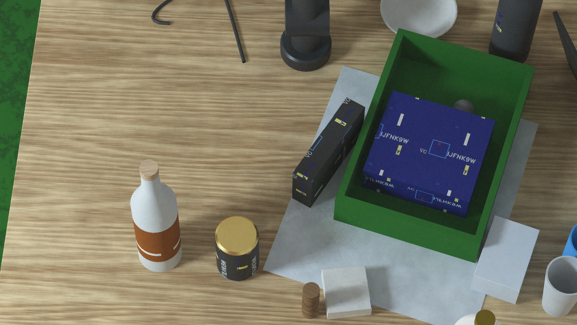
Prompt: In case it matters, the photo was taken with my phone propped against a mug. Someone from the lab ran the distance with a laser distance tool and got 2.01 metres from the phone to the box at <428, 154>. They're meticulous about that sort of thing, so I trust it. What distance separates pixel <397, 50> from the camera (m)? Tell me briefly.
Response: The distance between the lens and pixel <397, 50> is 2.08 metres.

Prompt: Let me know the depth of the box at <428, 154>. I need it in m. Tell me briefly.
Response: The depth at the box at <428, 154> is 2.01 metres.

